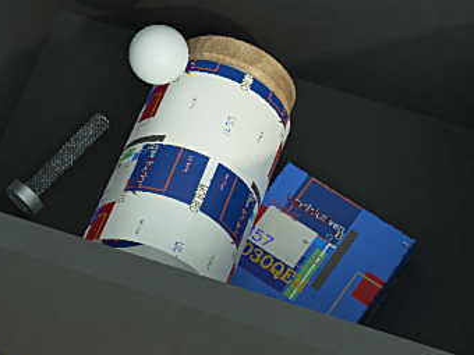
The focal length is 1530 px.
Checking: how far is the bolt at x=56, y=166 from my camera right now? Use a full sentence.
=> In camera coordinates, the bolt at x=56, y=166 has a depth of 76.2 centimetres.
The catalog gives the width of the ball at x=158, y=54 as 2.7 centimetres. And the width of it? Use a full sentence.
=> For the ball at x=158, y=54, the width is 2.7 centimetres.
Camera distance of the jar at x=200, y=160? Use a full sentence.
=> Seen from the camera, the jar at x=200, y=160 lies at a depth of 68.7 centimetres.
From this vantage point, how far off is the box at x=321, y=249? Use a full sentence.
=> Along the camera's viewing axis, the box at x=321, y=249 is 73.2 centimetres out.
